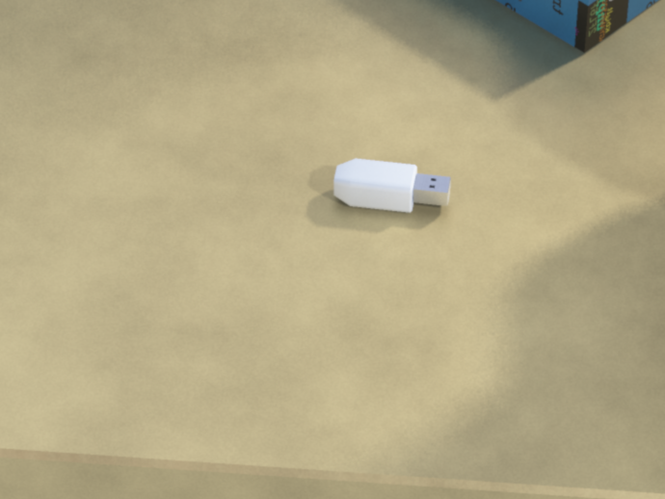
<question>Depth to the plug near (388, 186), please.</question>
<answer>The camera is 997 mm from the plug near (388, 186).</answer>
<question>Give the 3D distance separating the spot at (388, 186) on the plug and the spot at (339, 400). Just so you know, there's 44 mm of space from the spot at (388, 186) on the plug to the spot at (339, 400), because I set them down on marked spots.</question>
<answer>I get 44 mm.</answer>
